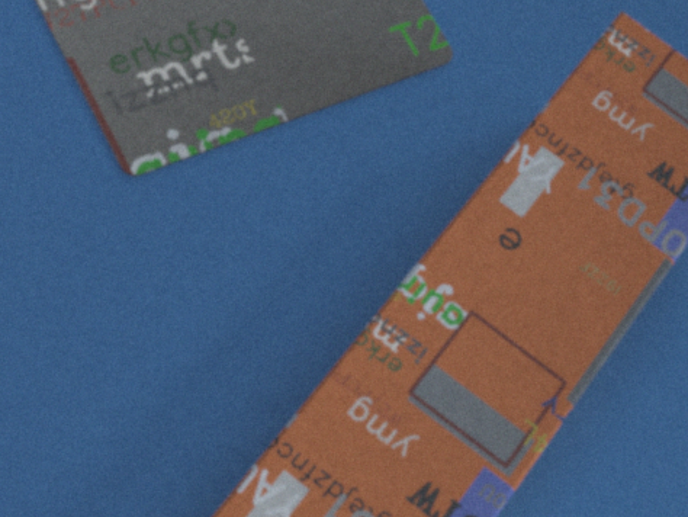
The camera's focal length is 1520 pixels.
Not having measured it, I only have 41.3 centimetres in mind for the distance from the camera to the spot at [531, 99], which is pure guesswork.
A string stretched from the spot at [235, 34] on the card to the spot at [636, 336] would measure 11.5 centimetres.
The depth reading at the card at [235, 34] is 35.4 centimetres.
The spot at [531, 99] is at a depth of 36.4 centimetres.
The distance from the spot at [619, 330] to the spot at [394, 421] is 5 centimetres.
